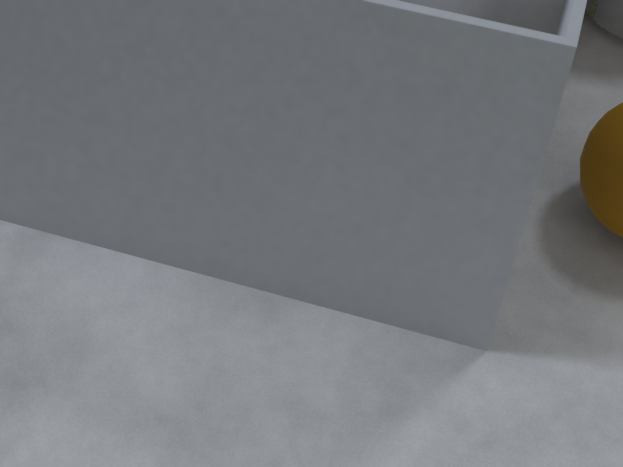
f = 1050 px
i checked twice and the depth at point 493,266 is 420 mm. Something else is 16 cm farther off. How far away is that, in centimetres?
58 cm
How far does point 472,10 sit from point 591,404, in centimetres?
26.9 cm
